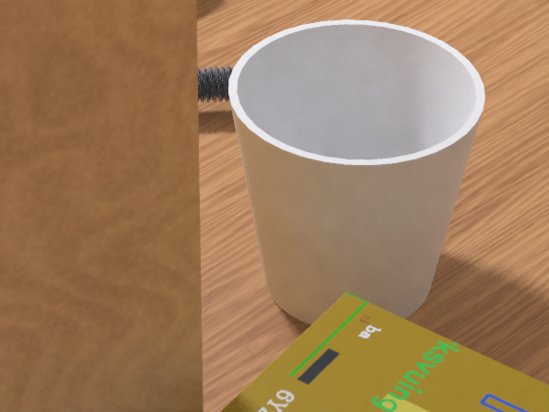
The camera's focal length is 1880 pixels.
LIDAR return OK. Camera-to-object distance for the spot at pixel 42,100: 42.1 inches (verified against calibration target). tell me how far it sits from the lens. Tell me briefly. 42.1 inches from the camera.
